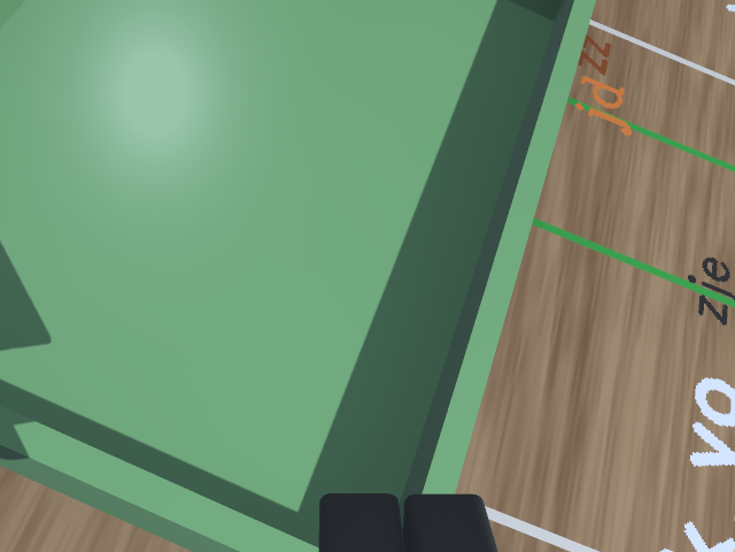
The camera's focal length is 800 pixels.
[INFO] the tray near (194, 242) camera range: 8 in
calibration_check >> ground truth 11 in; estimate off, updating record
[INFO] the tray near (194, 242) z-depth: 11 in
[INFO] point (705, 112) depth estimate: 15 in
